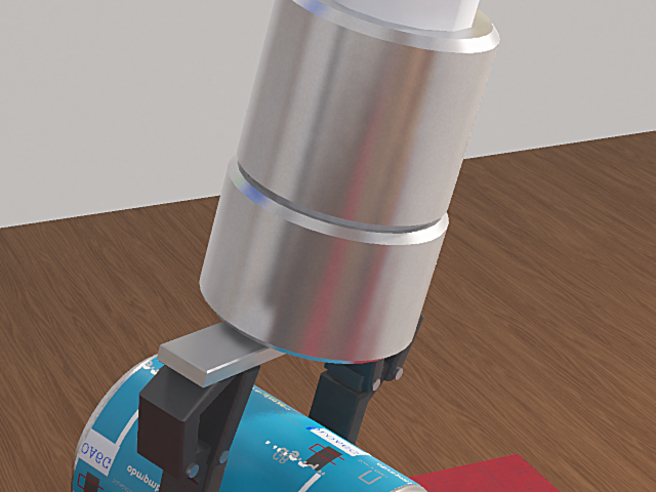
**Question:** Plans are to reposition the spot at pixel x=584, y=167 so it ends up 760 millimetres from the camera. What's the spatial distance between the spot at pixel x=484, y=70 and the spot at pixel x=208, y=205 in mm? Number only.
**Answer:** 3951

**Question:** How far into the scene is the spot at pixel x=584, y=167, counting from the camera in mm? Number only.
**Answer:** 4668

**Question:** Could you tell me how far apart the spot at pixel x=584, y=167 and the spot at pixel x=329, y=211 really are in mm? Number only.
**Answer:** 4227

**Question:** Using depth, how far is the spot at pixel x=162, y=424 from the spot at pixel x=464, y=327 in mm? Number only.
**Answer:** 3163

